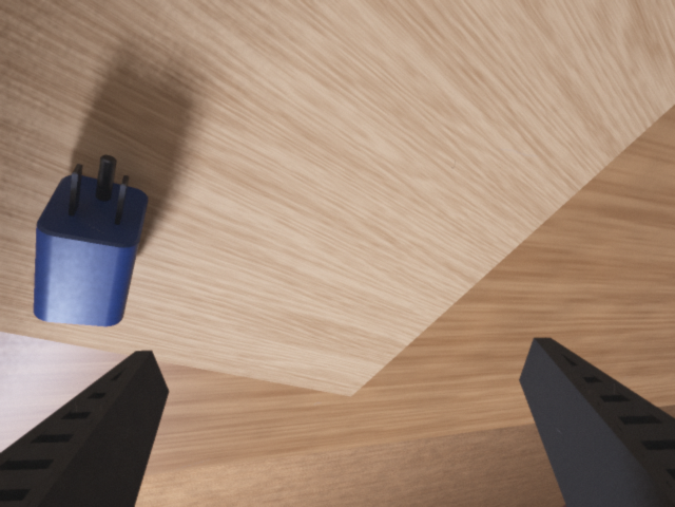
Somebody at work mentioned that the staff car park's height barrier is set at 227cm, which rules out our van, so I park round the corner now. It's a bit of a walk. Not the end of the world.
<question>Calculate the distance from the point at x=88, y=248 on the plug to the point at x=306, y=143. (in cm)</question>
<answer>8.5cm</answer>
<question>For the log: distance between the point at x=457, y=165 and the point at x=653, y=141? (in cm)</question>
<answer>11.5cm</answer>
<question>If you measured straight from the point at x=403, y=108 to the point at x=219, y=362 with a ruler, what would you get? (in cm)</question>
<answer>17.2cm</answer>
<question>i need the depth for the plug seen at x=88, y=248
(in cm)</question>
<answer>11.8cm</answer>
